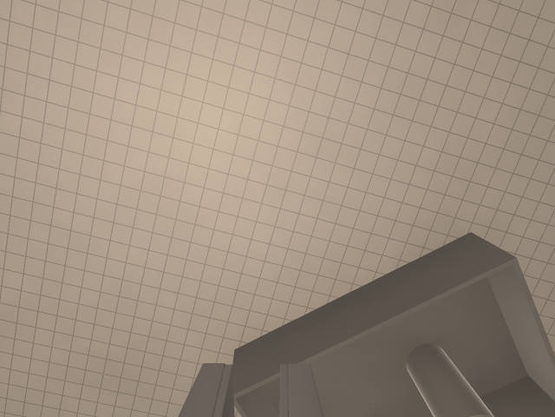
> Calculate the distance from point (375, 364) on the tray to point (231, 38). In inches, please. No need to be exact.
8 inches.
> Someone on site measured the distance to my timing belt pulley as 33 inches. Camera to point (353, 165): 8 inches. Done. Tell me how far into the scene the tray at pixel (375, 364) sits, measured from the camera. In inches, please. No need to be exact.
9 inches.
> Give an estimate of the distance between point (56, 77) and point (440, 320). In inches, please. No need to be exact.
10 inches.
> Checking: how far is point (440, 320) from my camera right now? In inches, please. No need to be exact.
9 inches.
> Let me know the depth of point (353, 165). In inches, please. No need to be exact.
8 inches.
